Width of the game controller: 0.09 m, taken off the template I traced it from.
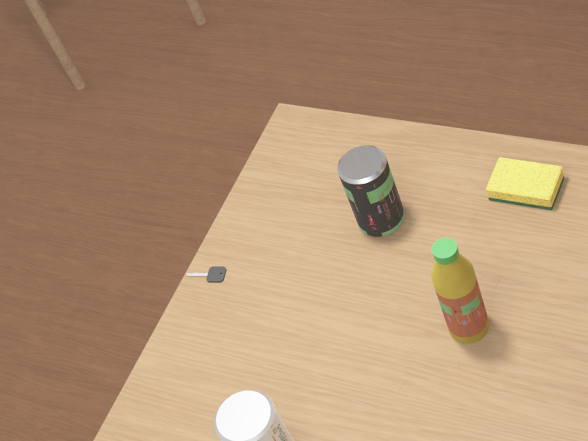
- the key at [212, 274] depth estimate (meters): 1.79
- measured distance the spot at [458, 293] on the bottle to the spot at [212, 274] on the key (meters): 0.41
